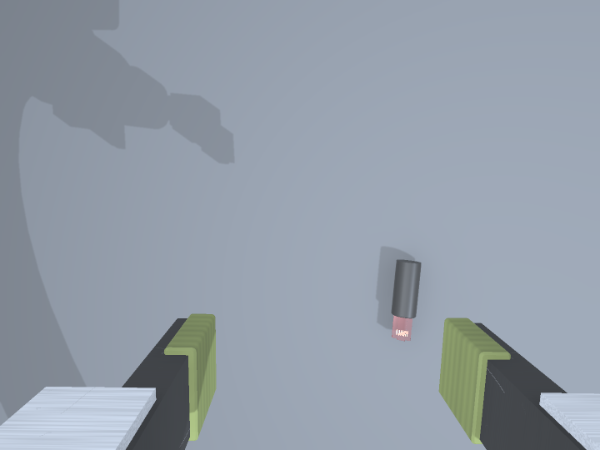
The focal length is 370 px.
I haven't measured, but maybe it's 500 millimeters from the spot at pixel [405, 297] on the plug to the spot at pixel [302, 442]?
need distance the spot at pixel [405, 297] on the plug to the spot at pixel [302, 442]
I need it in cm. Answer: 13.5 cm
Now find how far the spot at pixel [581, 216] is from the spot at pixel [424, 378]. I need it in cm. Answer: Somewhere around 13.6 cm.
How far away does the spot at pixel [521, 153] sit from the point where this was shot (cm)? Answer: 22.1 cm, roughly.
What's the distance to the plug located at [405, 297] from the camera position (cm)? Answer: Approximately 22.9 cm.
